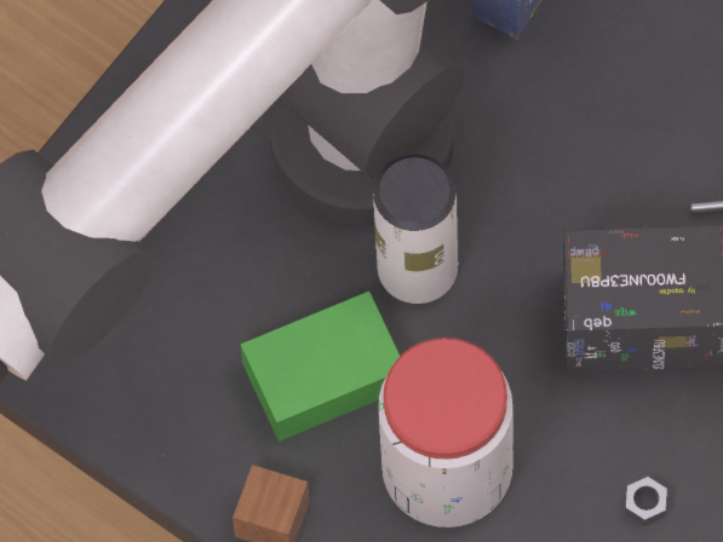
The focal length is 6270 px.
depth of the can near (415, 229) 4 m
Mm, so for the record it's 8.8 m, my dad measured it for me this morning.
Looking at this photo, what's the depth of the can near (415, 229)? 8.8 m
